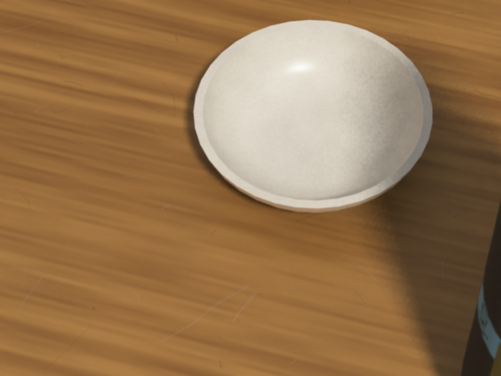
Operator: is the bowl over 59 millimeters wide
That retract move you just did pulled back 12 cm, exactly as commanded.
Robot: Yes.
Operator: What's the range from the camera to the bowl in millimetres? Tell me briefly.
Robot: Around 450 millimeters.
